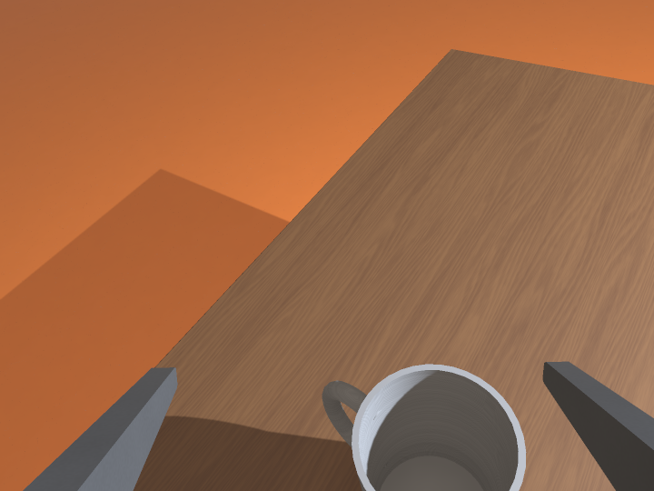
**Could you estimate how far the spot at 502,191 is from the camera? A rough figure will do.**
~47 cm

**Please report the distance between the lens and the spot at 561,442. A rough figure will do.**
~32 cm

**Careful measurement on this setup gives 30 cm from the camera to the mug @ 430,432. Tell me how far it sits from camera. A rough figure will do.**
30 cm

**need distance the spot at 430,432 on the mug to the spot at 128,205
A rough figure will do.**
~162 cm

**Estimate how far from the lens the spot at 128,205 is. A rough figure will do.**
~172 cm

